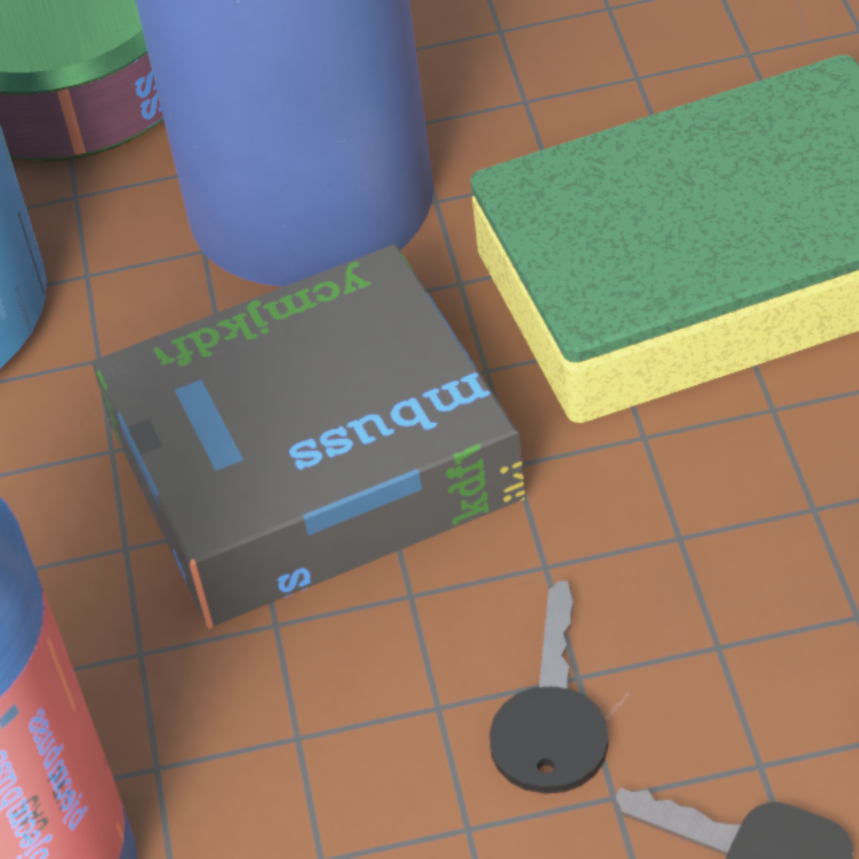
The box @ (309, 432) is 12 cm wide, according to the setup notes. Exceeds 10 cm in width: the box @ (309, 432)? Yes
